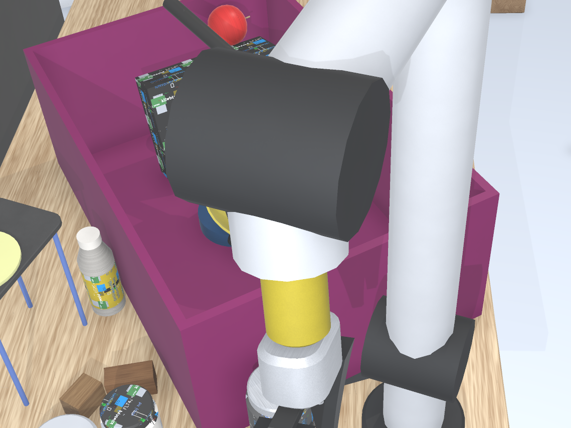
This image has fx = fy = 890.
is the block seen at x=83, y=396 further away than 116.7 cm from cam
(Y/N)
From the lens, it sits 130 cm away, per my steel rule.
Y
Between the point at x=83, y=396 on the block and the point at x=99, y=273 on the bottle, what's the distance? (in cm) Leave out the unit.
19.4
